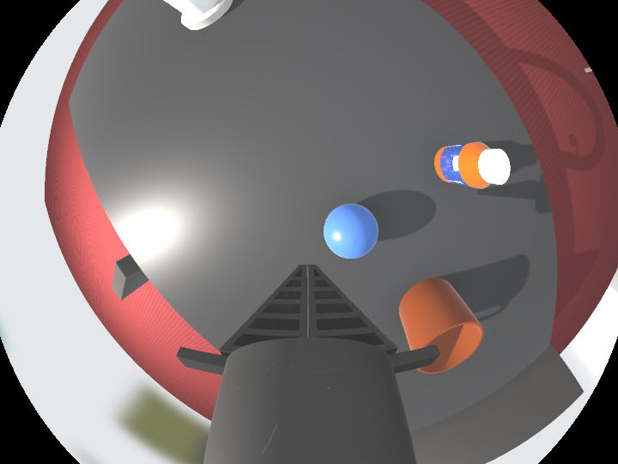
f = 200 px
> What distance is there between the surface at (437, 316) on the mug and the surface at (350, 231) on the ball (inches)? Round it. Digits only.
5
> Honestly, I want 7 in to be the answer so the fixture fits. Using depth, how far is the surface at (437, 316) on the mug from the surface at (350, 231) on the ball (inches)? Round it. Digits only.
5
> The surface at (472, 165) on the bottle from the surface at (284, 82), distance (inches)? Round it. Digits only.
8
